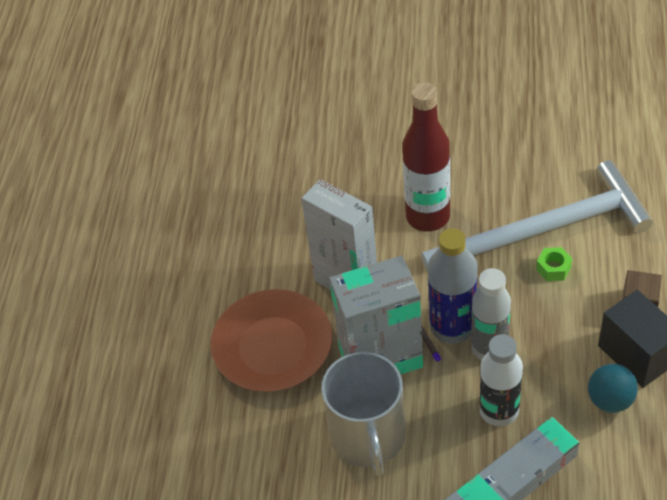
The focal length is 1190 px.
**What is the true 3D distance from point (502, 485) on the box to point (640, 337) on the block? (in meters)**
0.24 m.

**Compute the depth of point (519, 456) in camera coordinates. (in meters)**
1.33 m.

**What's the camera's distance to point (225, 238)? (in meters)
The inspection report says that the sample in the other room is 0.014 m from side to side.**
1.6 m.

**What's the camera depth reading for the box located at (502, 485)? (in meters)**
1.31 m.

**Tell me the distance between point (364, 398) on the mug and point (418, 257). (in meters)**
0.23 m.

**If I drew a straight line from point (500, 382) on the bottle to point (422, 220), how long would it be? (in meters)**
0.32 m.

